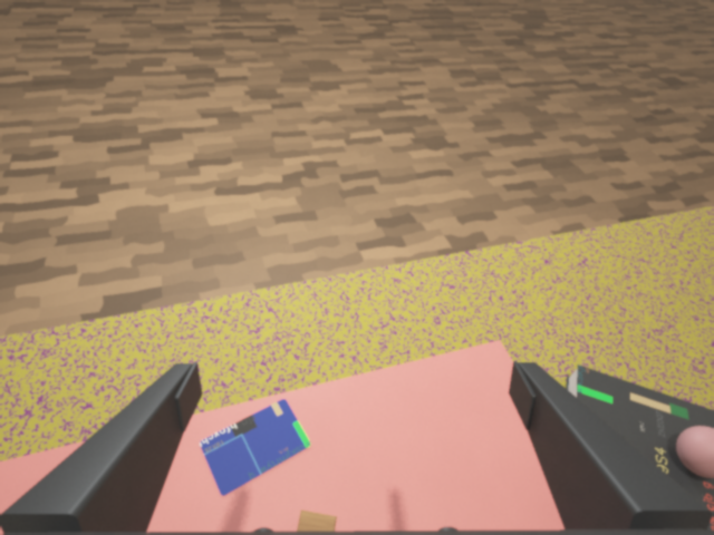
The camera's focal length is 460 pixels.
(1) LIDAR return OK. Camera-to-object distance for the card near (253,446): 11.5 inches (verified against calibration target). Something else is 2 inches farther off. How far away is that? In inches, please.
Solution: 13.5
